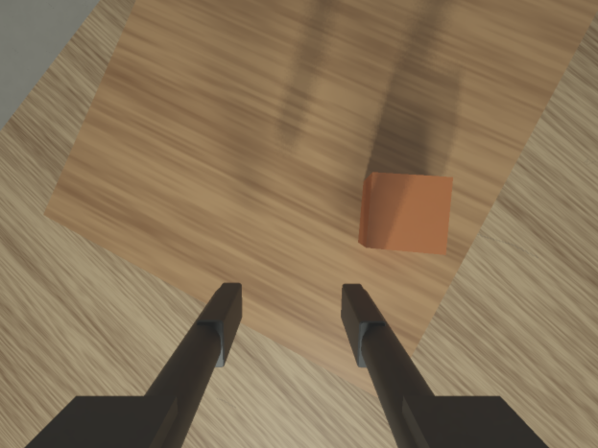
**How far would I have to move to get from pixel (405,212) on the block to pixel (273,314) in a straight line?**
10.3 cm

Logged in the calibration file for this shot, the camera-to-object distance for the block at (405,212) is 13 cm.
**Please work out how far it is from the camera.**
13 cm

